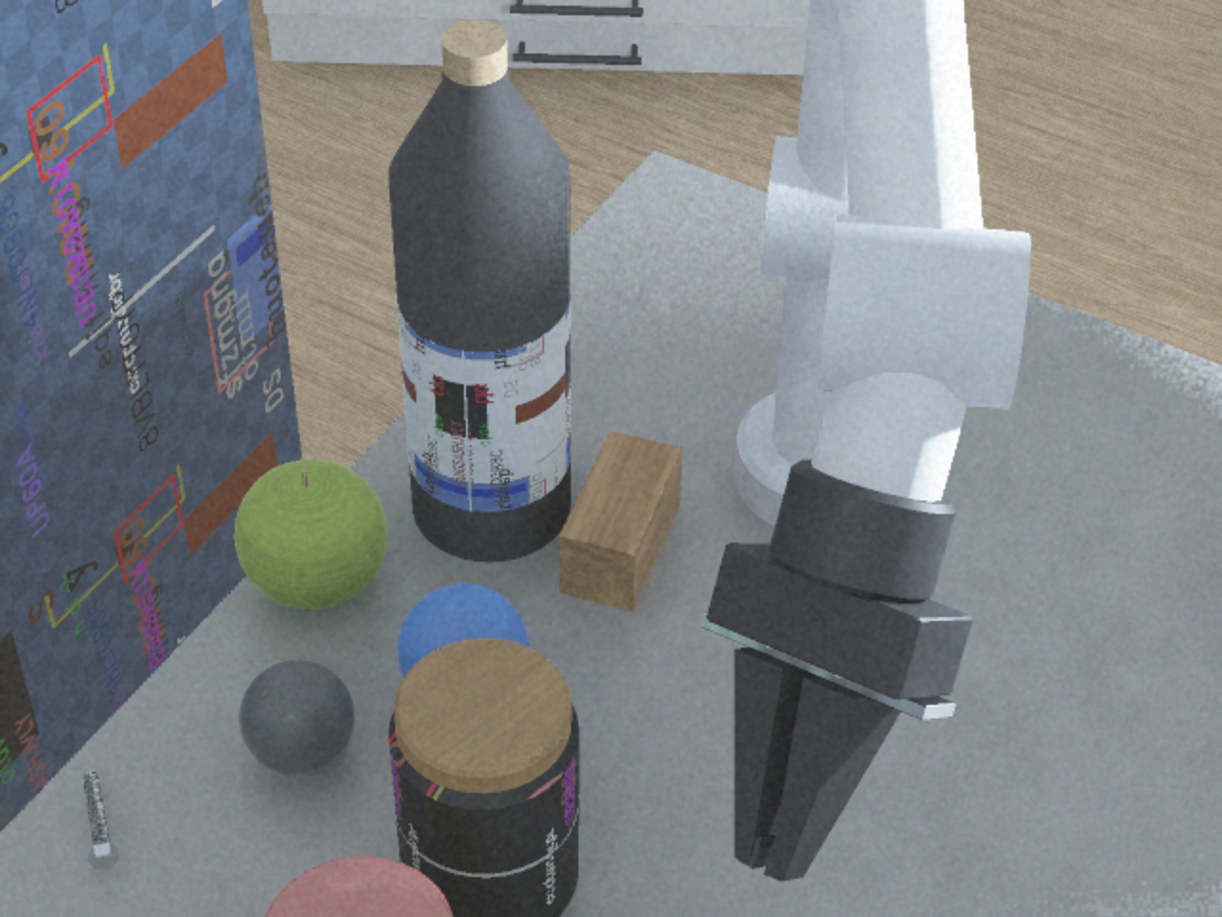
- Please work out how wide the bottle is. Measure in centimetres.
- 8.5 centimeters.
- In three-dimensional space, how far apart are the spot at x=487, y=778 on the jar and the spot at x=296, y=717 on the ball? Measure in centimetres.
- 15.8 centimeters.
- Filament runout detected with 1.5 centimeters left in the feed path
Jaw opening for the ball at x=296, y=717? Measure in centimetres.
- 5.5 centimeters.
